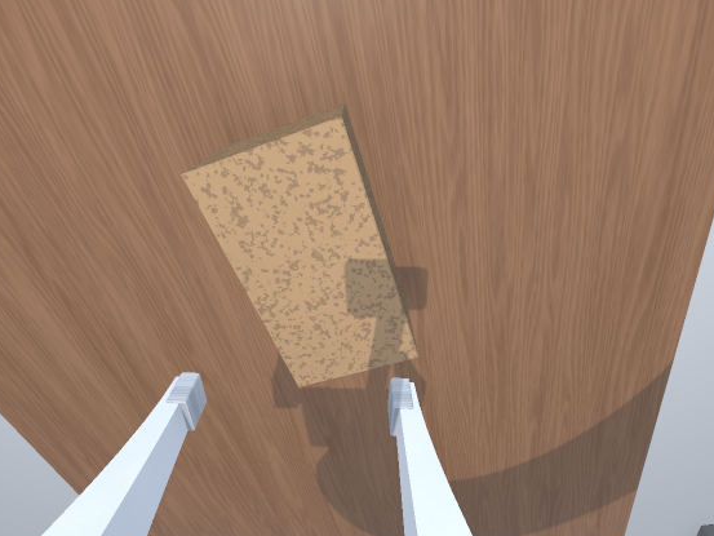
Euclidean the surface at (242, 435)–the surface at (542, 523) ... 35.9 centimetres
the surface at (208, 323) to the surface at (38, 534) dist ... 223.1 centimetres
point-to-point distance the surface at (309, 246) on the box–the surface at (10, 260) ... 23.5 centimetres
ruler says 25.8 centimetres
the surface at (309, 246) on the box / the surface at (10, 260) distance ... 25.8 centimetres
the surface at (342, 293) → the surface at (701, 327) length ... 155.5 centimetres
